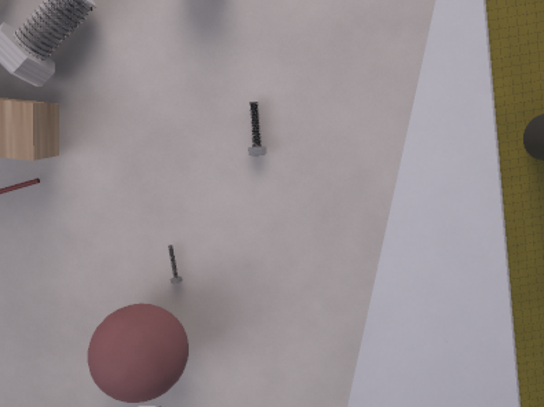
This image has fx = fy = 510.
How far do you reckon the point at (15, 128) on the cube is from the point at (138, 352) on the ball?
I get 137 mm.

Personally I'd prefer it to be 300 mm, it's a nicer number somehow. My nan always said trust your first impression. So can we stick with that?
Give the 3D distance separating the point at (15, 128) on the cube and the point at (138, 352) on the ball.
That's roughly 137 mm.

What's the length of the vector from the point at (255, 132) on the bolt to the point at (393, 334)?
Somewhere around 158 mm.

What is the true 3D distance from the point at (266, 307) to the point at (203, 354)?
About 53 mm apart.

